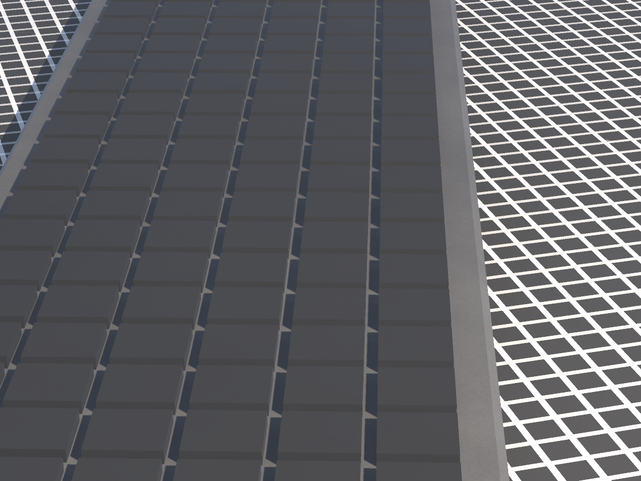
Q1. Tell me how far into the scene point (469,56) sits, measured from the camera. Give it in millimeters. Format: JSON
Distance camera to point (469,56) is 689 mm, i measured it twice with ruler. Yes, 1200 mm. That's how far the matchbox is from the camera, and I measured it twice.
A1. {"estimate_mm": 689}

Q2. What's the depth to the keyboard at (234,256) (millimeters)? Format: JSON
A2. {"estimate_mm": 476}

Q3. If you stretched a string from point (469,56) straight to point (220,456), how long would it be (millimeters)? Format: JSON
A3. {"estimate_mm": 336}

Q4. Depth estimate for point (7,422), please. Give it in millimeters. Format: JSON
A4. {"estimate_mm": 396}

